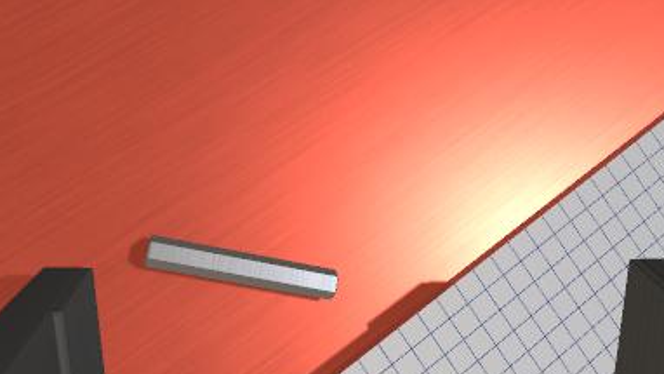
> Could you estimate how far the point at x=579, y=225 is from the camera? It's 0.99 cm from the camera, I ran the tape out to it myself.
It looks closer to 0.995 meters, so I'd double-check that 0.99 cm.
